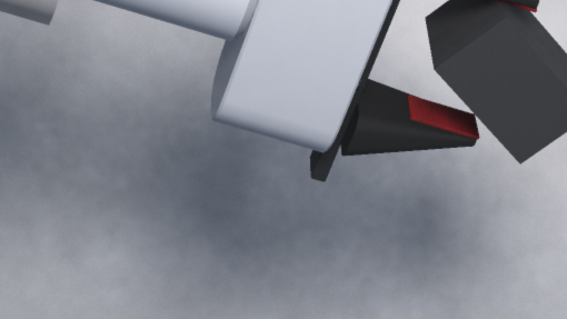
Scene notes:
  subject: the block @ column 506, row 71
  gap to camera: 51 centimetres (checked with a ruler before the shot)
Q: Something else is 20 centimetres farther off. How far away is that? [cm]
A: 71
